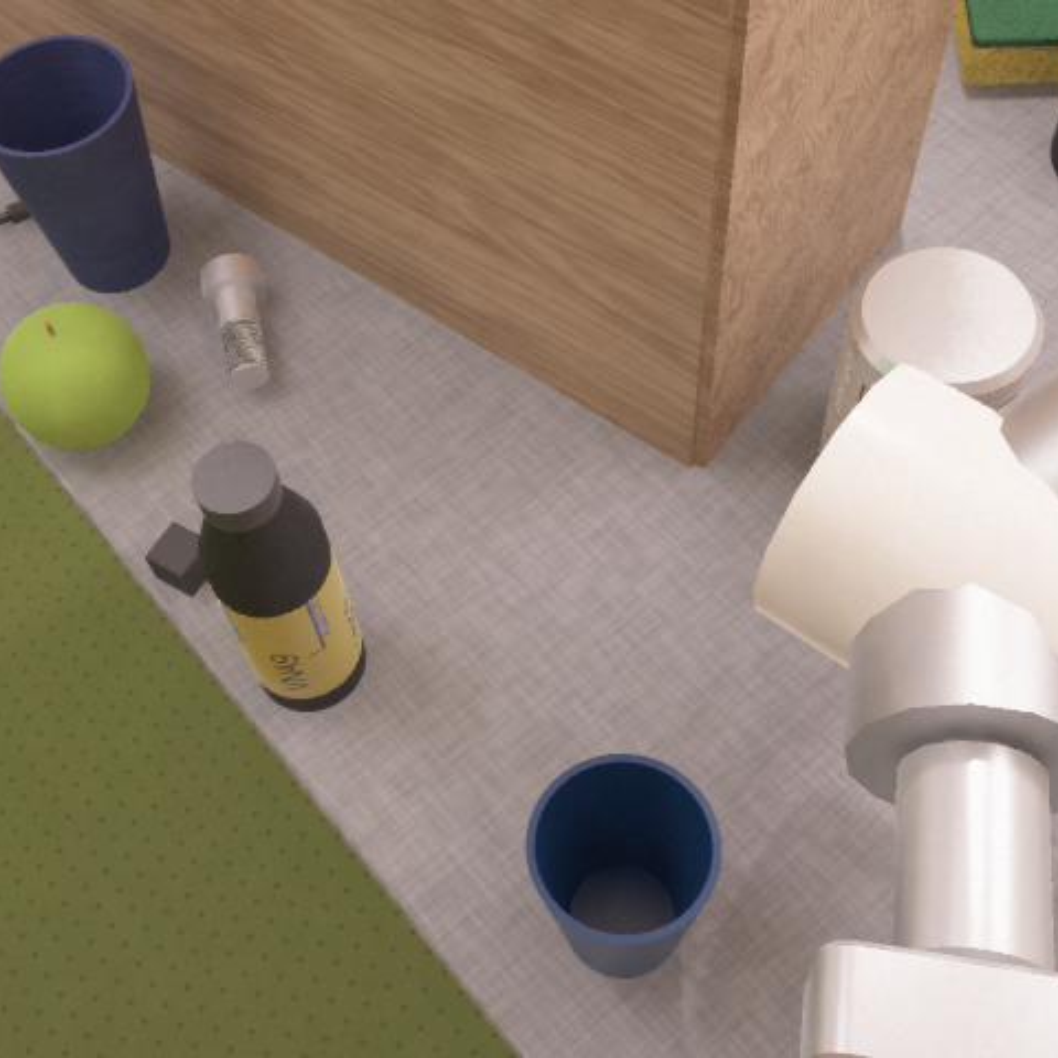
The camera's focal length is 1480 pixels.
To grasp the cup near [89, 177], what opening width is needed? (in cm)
about 6.9 centimeters

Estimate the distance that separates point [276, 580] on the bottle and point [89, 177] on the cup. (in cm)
about 25.2 centimeters

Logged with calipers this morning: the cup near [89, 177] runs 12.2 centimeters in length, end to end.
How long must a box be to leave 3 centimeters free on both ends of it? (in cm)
18.2 centimeters

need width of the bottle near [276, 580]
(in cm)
about 4.6 centimeters

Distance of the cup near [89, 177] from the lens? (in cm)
about 68.3 centimeters

